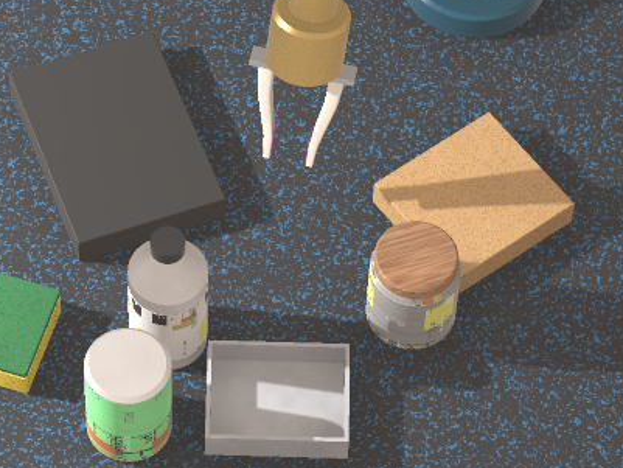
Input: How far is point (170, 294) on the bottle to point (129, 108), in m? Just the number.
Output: 0.27
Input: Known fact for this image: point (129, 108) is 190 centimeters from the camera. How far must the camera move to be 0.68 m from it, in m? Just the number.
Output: 1.22
